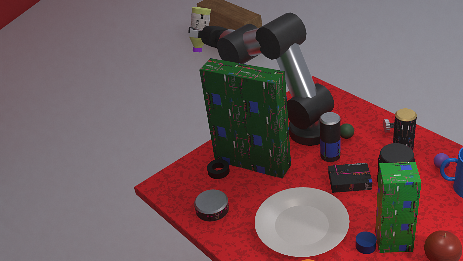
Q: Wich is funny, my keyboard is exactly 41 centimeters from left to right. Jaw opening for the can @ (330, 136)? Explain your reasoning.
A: Depth ≈ 150.6 cm
Edges: (320, 137), (340, 137)
Span in the image = 340 − 320 = 20 px
Focal length ≈ 580 px
True span = depth × span in the image ÷ focal length = 150.6 × 20 ÷ 580 = 5.2 cm
